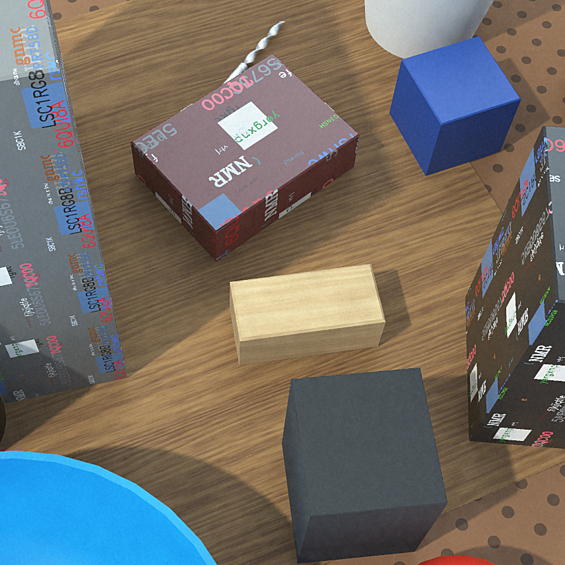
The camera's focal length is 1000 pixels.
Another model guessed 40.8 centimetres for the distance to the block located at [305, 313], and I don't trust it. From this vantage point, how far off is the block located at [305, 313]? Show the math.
Actual size ≈ 3.8 cm
Edges: (301, 272), (312, 354)
Size in pixels = √((312 − 301)² + (354 − 272)²) = 83 px
Distance from the camera = focal length × actual size ÷ size in pixels = 1000 × 3.8 ÷ 83 = 45.8 cm
